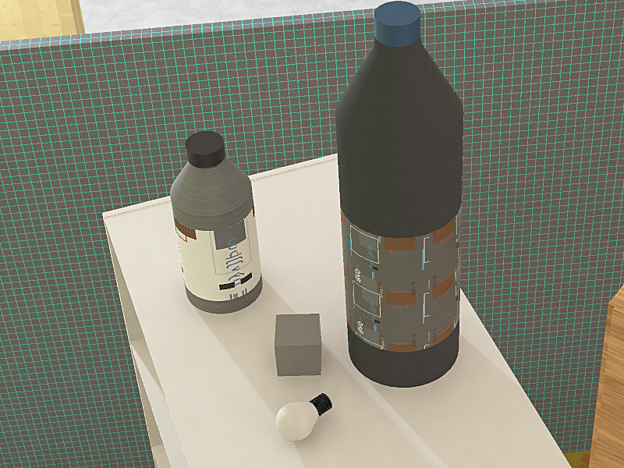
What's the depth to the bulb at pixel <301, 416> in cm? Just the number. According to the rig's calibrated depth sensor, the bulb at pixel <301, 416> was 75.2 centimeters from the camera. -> 75.2
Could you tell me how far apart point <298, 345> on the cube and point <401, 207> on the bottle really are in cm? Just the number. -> 12.7
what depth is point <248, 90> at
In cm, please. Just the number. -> 123.7
